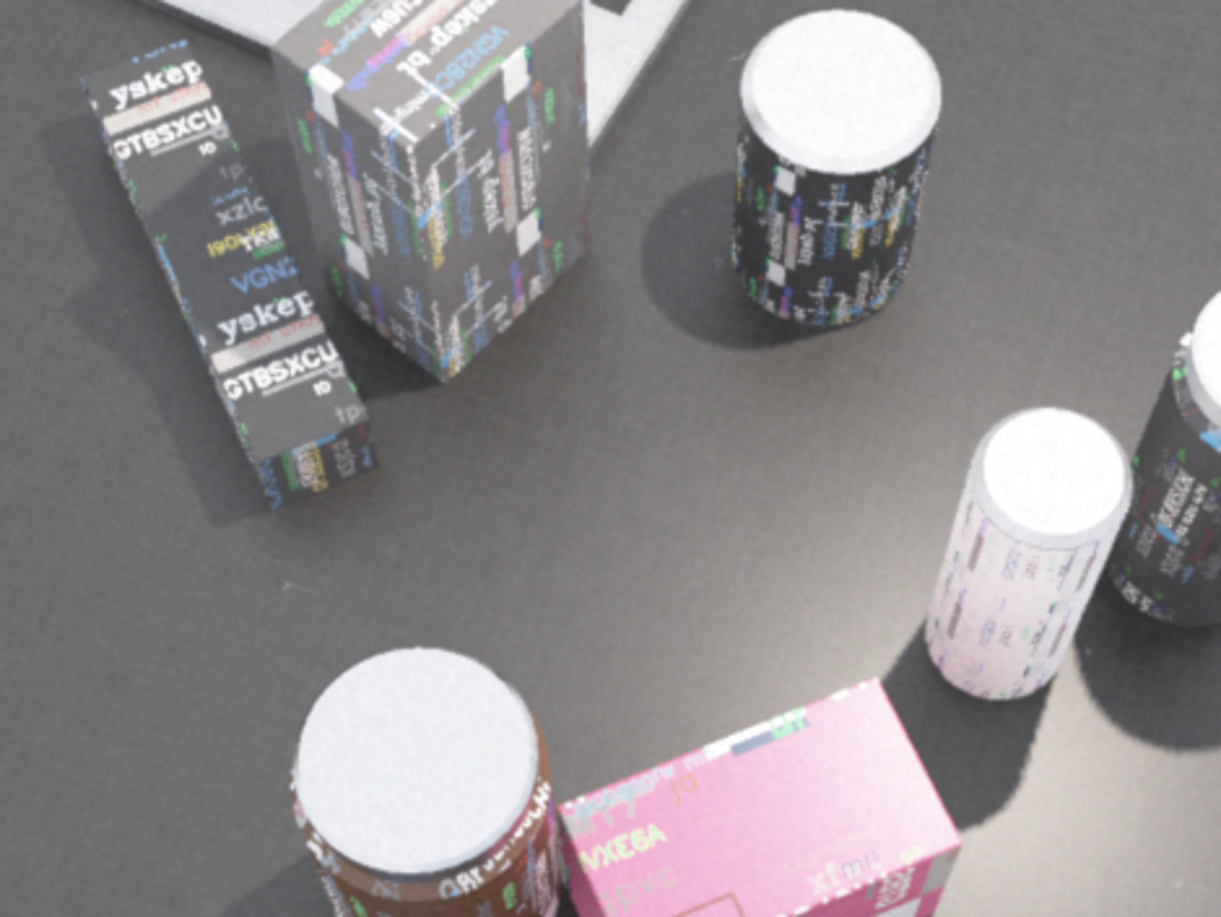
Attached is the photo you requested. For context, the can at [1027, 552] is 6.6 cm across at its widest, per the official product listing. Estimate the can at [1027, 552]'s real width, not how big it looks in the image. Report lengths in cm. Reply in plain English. 6.6 cm wide.
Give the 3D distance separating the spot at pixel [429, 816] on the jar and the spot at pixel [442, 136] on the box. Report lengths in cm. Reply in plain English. I get 32.7 cm.
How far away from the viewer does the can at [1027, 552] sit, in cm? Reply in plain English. The camera is 96.3 cm from the can at [1027, 552].
